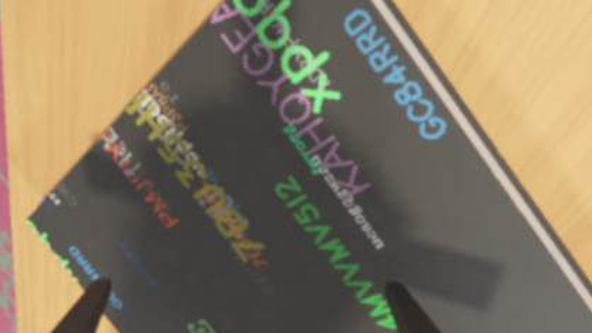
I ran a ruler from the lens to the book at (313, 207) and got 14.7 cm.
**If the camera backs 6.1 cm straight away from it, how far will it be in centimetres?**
20.8 cm.

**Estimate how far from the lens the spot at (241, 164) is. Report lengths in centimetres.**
~15.2 cm.

